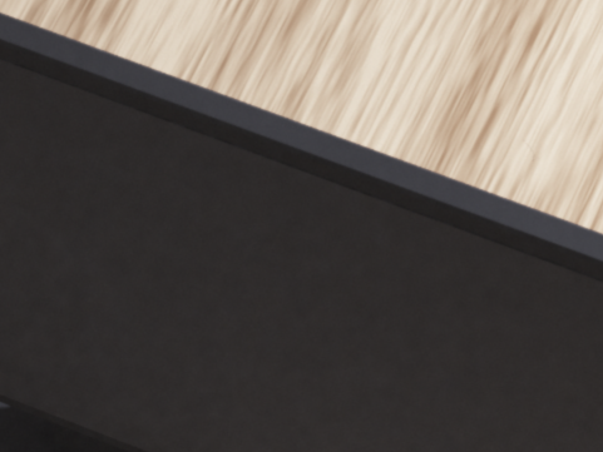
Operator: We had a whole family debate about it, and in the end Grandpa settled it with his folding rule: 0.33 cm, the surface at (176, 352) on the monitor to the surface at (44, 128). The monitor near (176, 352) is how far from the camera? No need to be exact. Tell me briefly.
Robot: That's 85 cm.
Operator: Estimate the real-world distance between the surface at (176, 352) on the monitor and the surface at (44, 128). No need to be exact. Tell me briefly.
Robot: That 0.33 cm doesn't fit this picture. I'd estimate 15 cm.
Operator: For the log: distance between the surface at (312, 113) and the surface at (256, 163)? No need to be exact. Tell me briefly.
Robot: Looks like 43 cm.
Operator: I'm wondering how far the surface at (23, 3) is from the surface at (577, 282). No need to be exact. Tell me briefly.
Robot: 50 cm or so.
